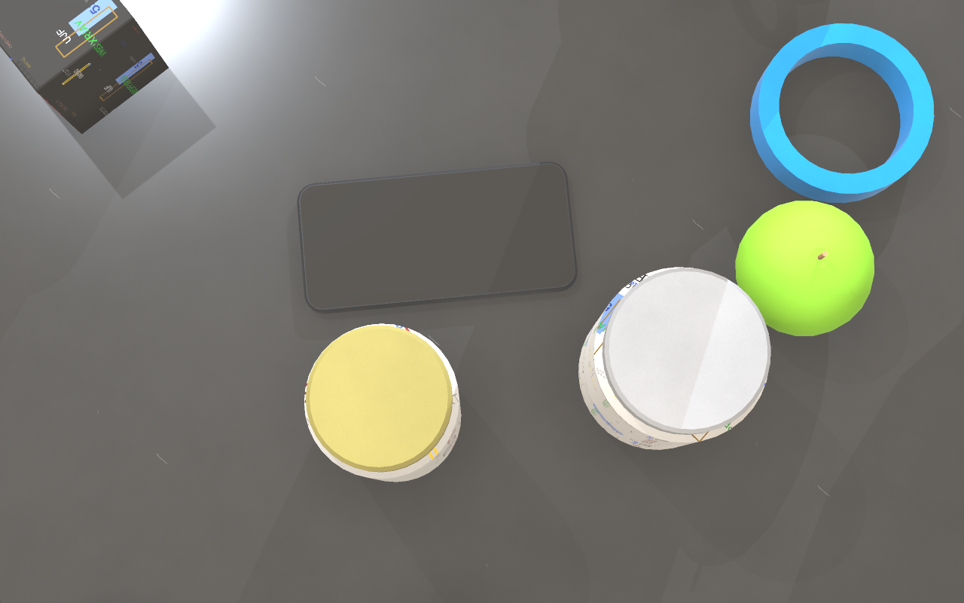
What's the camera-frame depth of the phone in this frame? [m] Somewhere near 0.77 meters.
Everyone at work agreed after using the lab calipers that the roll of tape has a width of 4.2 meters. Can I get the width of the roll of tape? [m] 4.2 meters can't be right. It looks like about 0.1 meters.
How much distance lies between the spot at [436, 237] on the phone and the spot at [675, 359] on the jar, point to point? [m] It's about 0.18 meters.
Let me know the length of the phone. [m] It's 0.15 meters long.
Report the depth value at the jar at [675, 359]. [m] It's about 0.64 meters away.
